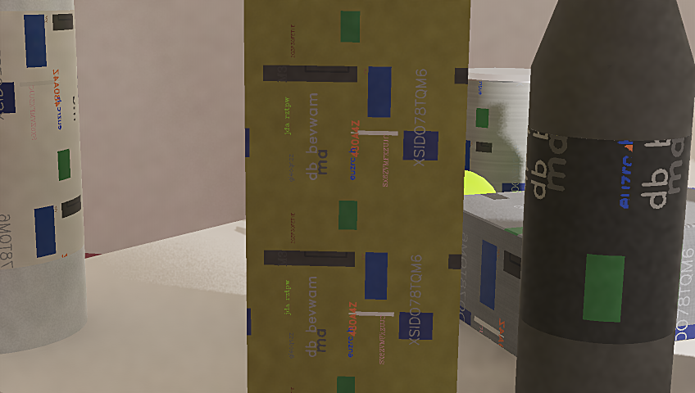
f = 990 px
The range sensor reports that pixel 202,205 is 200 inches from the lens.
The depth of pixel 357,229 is 15.2 inches.
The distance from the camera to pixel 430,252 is 15.3 inches.
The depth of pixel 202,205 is 200 inches.
